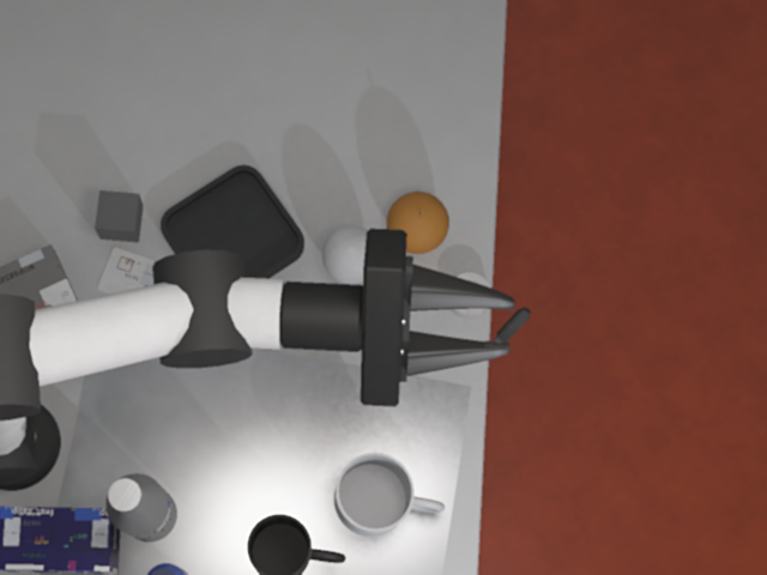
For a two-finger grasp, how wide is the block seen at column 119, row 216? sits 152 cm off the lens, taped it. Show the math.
Distance from the camera ≈ 152.0 cm (your figure)
Endpoints: (97, 213), (140, 218)
Span in the image = √((140 - 97)² + (218 - 213)²) = 43 px
Focal length ≈ 1350 px
True span = distance from the camera · span in the image / focal length = 152.0 · 43 / 1350 = 4.8 cm
